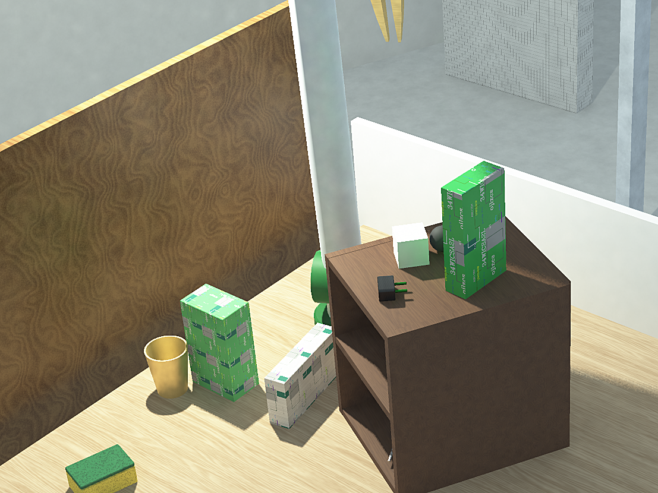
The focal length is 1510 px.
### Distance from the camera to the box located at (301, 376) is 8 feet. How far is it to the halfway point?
4 feet

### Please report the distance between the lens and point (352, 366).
7.9 feet

